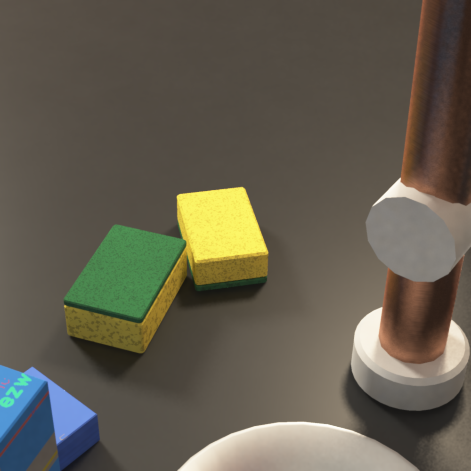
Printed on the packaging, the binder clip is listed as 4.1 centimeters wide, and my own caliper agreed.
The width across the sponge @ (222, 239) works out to 6.4 centimeters.
